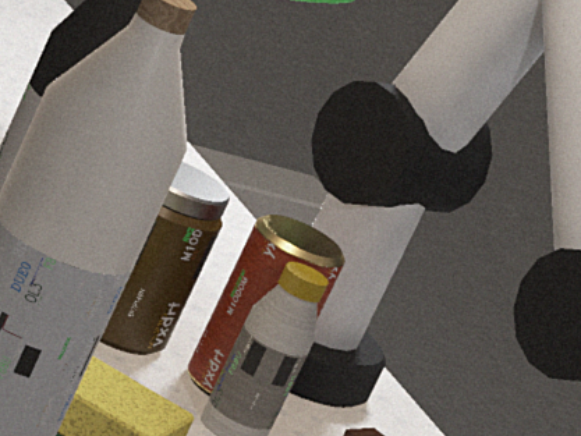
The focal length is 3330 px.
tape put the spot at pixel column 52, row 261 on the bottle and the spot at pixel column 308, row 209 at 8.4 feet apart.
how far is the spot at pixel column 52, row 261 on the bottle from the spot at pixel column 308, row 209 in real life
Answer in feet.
8.4 feet
